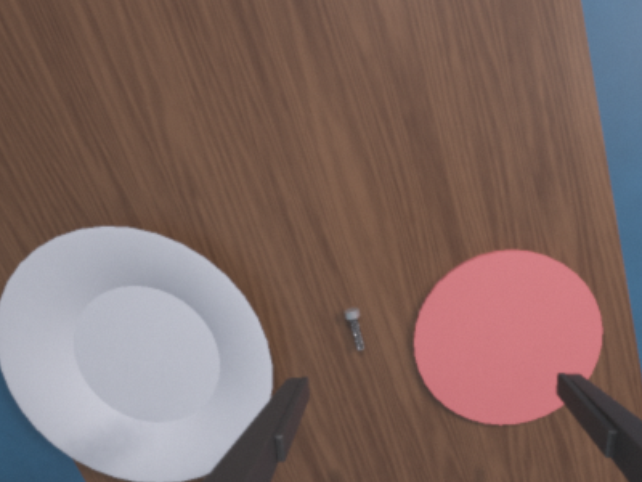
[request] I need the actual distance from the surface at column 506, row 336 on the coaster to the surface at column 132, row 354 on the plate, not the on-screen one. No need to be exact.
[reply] 20 centimetres
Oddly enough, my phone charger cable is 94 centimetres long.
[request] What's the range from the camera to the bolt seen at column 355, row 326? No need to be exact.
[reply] 20 centimetres
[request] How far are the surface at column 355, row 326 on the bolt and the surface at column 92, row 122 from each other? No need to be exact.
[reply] 16 centimetres
